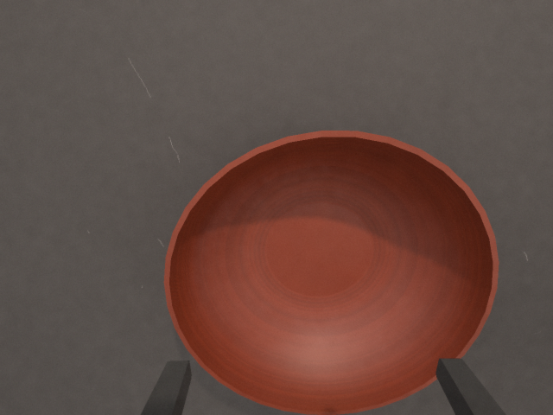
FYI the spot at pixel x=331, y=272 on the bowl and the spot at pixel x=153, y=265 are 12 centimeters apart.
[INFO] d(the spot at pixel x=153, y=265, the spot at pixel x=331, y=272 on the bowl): 12 centimeters
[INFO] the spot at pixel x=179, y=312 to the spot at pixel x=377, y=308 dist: 12.7 centimeters
